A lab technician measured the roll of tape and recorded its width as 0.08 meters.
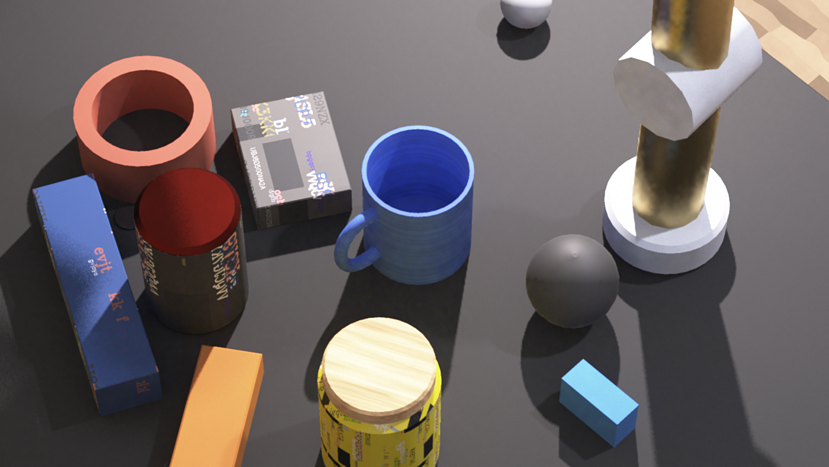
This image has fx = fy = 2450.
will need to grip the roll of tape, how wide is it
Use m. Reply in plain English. 0.08 meters wide.
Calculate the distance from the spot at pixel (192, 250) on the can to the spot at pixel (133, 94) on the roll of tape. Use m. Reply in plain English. It comes to 0.18 meters.
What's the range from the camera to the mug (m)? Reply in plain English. 1.39 meters from the camera.
